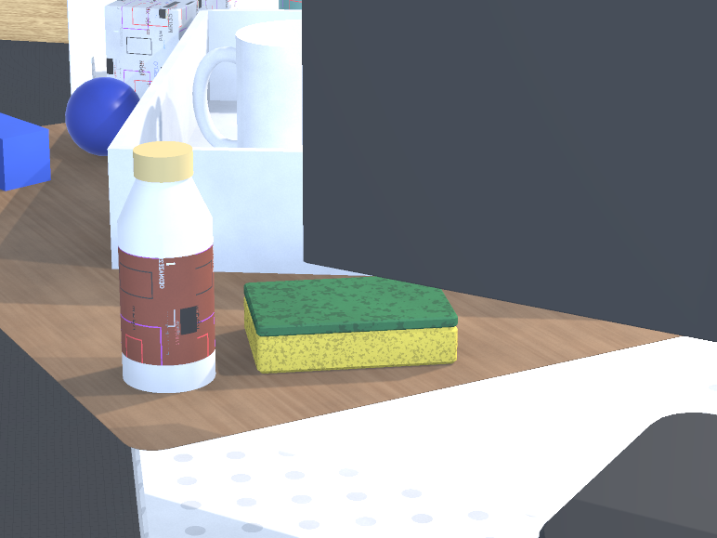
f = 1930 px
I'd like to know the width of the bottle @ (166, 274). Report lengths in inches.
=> Approximately 1.8 inches
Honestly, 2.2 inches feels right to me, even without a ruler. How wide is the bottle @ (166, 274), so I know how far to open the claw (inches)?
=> Approximately 1.8 inches
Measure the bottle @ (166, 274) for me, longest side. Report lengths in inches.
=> Approximately 5 inches
